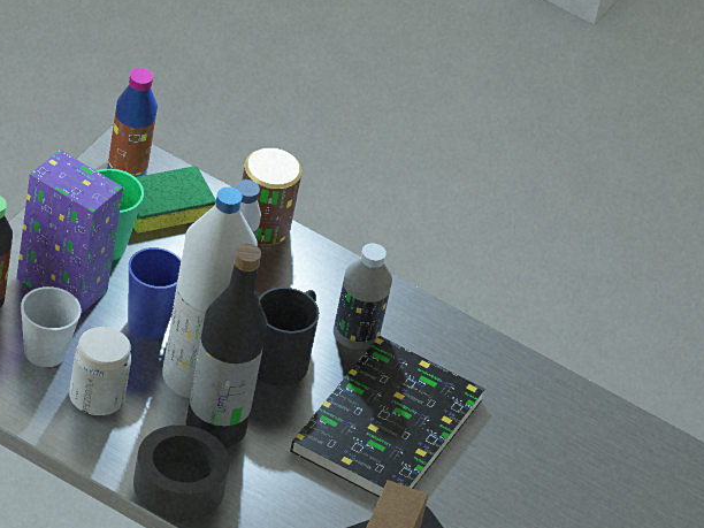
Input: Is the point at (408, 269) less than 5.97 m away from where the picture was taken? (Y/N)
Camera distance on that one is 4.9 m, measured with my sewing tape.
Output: Y.
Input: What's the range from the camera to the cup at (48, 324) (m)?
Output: 3.74
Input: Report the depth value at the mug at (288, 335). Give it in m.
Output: 3.7
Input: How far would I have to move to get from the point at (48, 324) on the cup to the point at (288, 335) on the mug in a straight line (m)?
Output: 0.23
